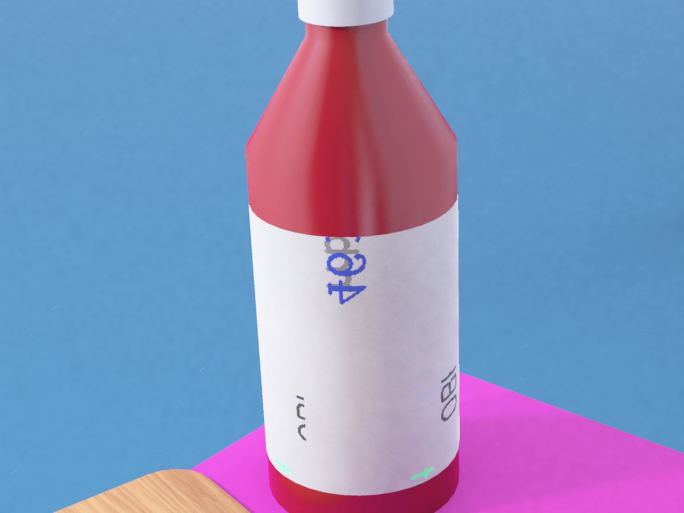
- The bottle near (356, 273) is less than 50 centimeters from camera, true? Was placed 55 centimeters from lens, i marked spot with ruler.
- No.
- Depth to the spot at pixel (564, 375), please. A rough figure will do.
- 247 centimeters.
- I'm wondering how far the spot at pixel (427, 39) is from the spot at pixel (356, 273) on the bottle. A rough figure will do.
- 397 centimeters.
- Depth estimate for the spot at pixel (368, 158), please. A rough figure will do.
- 54 centimeters.
